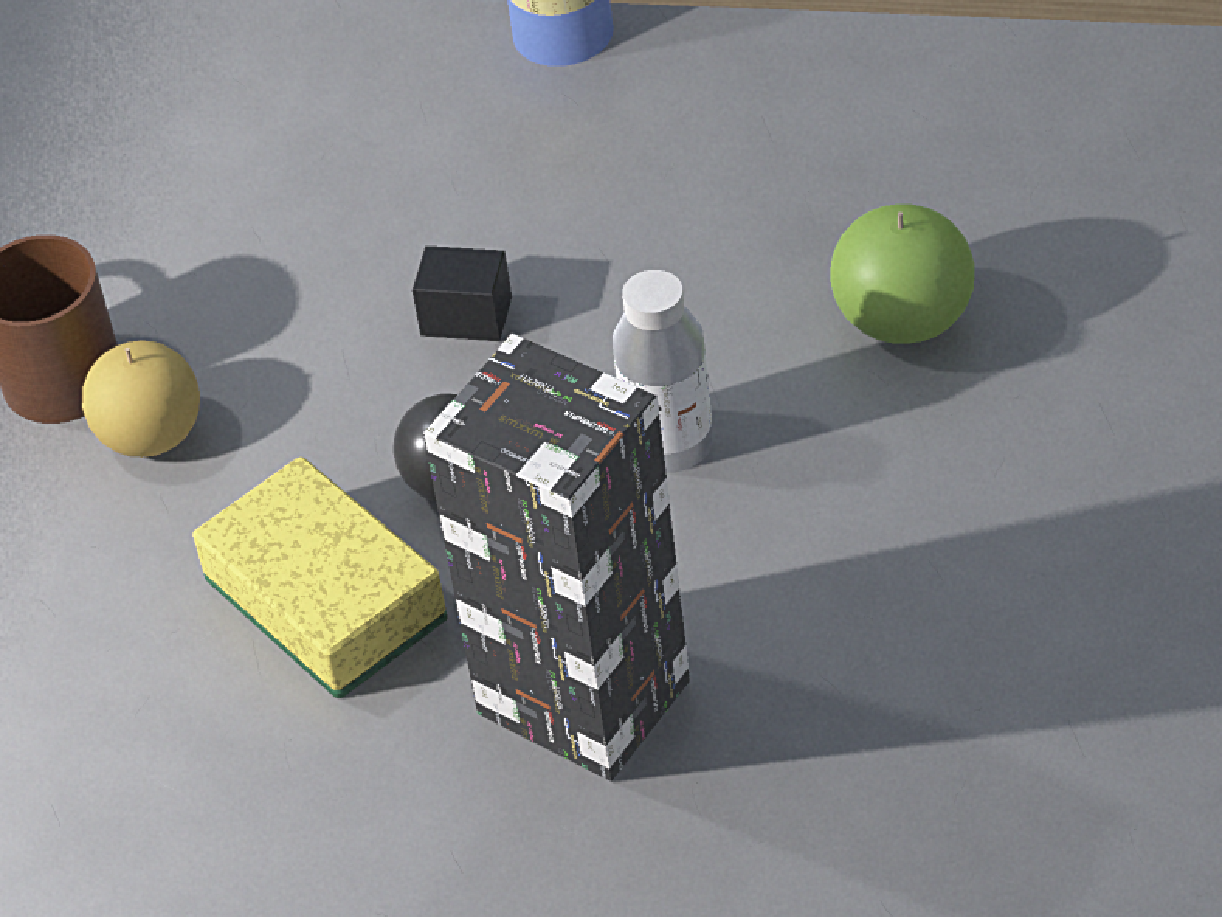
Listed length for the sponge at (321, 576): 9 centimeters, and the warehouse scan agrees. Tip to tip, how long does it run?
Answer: 9 centimeters
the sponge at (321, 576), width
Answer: 6 centimeters
